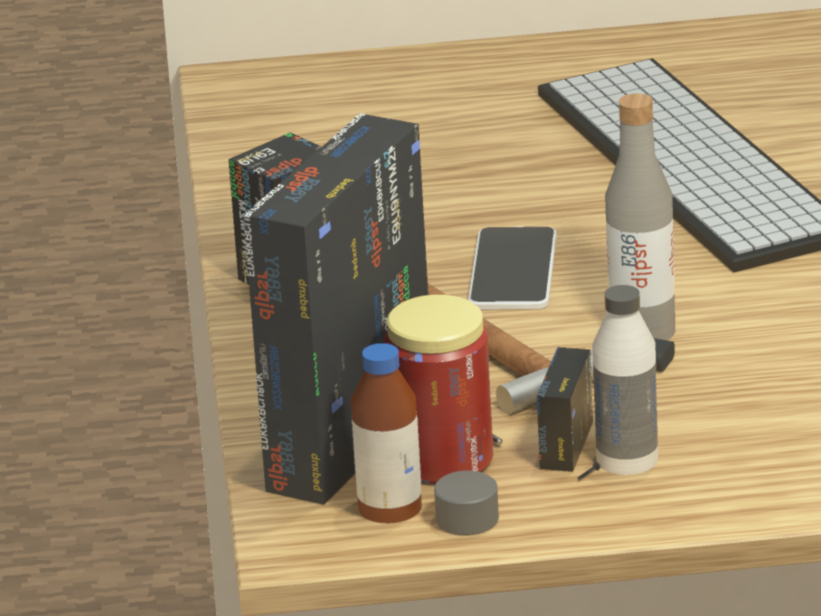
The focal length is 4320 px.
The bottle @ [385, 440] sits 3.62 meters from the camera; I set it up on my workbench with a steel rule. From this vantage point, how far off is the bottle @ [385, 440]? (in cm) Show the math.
Distance from the camera = 362.0 cm (from the question)
Answer: 362.0 cm
